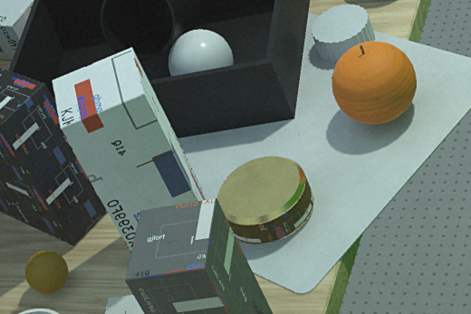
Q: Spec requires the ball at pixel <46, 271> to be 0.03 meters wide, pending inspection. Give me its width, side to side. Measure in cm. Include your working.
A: Distance ~ 124.7 cm
Endpoints: (25, 272), (67, 272)
Apparent span = 67 - 25 = 42 px
Focal length ~ 1350 px
True span = distance * apparent span / focal length = 124.7 * 42 / 1350 = 3.9 cm
